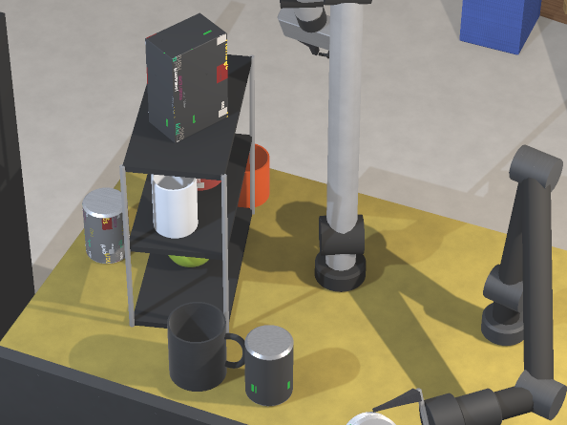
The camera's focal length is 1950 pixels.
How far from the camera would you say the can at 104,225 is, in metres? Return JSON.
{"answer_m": 3.17}
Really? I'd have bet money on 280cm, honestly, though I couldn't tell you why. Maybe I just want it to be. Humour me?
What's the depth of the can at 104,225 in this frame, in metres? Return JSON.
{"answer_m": 3.17}
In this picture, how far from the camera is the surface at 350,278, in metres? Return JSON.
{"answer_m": 3.17}
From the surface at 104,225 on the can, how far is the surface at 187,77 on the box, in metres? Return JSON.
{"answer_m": 0.39}
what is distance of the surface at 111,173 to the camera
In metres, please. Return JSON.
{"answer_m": 4.45}
